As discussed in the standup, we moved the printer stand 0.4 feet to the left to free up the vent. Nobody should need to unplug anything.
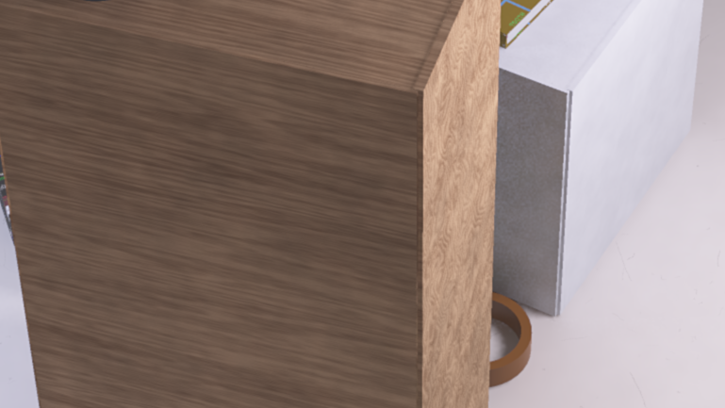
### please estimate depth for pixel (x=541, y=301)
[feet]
Roughly 8.2 feet.

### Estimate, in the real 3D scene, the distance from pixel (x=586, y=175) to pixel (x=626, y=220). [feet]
Roughly 0.6 feet.

